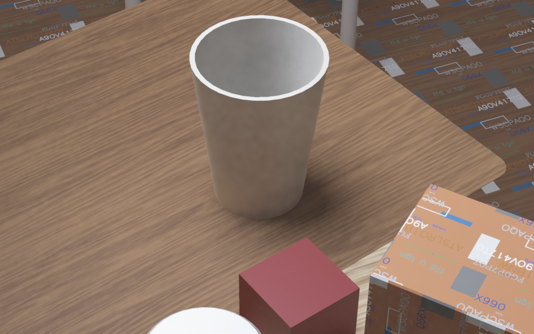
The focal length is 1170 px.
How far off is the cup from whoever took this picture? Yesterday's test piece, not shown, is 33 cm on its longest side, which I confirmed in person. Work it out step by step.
Real span ≈ 12.4 cm
Opposite edges: (228, 210), (267, 16)
Span in the image = √((267 − 228)² + (210 − 16)²) = 198 px
Distance from the camera = focal length × real span ÷ span in the image = 1170 × 12.4 ÷ 198 = 73.3 cm
